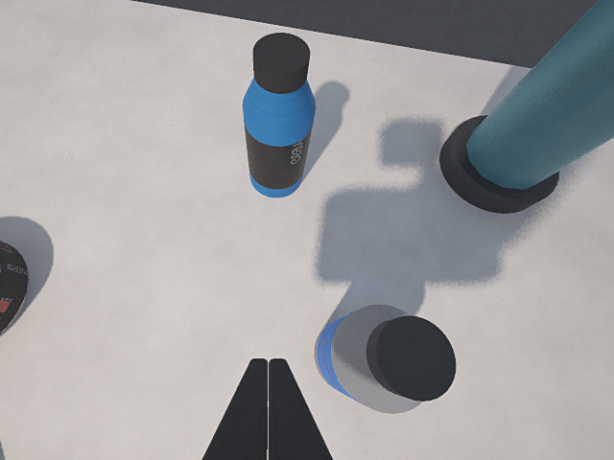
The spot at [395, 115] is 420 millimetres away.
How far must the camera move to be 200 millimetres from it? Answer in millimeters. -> 220
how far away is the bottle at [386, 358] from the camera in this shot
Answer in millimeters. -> 164
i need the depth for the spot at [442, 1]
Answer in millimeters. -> 2133
